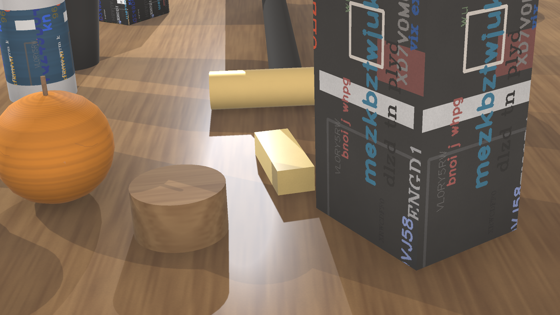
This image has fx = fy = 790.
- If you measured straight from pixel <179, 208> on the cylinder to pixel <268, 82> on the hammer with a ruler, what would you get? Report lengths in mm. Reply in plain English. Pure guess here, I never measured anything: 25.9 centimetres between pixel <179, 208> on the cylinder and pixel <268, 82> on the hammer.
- It comes to 198 mm.
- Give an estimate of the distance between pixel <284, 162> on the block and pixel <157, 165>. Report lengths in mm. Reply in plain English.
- Just about 84 mm.
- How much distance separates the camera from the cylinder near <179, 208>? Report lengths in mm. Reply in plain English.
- It's about 365 mm away.
